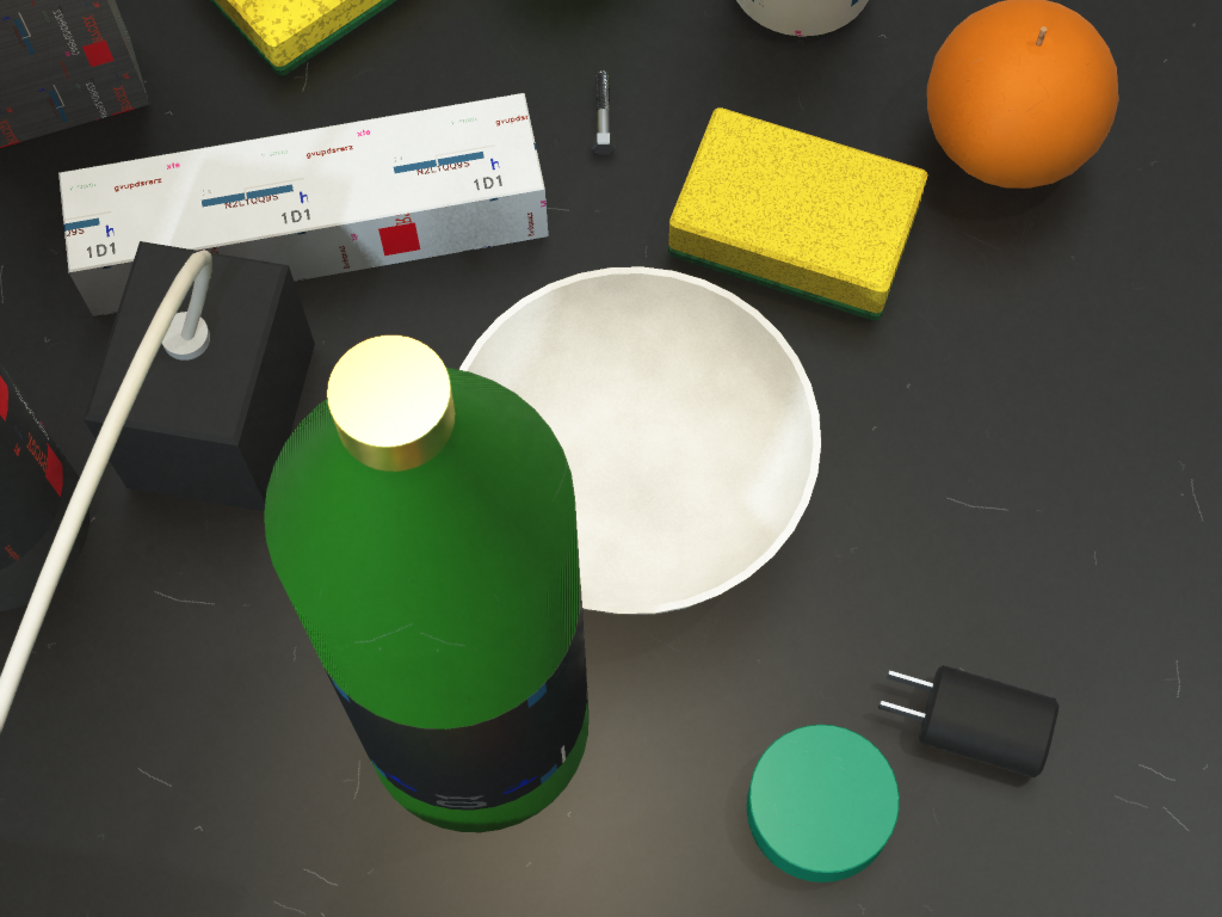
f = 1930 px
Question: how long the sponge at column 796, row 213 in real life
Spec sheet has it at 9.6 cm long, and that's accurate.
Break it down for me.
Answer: True size ~ 9.6 cm (your figure)
No estimate is needed, so the answer is 9.6 cm.
